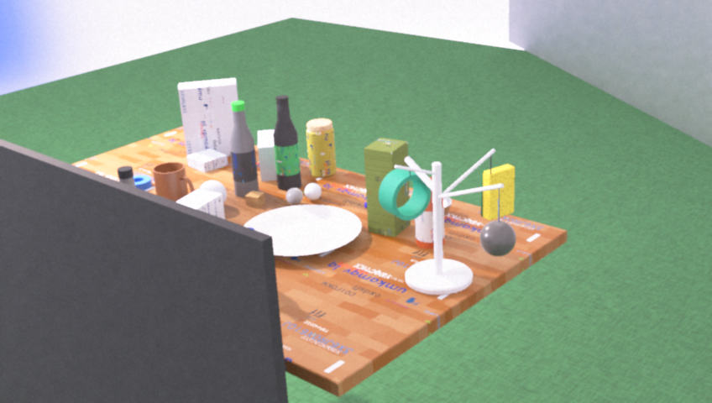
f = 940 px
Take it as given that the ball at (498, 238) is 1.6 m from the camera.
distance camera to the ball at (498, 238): 1.6 m
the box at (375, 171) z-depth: 2 m
